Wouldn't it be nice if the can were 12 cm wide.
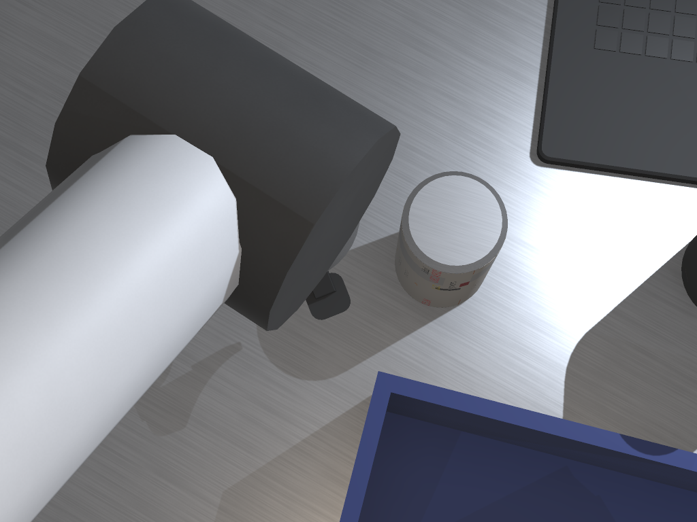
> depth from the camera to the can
70.2 cm
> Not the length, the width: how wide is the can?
6.3 cm
